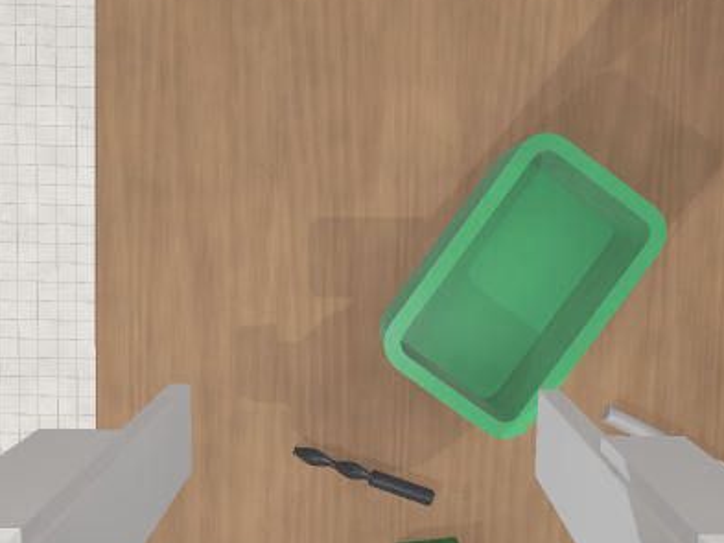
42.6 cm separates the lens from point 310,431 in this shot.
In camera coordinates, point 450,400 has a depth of 36.7 cm.
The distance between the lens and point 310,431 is 42.6 cm.
